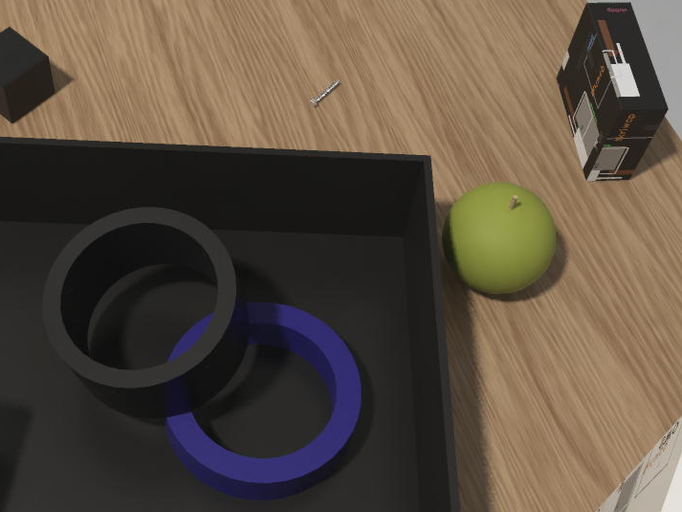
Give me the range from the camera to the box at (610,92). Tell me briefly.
Roughly 626mm.
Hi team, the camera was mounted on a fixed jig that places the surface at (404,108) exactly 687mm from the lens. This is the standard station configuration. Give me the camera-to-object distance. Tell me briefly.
It's 687mm away.
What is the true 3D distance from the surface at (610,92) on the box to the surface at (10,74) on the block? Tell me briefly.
Straight line: 351mm.
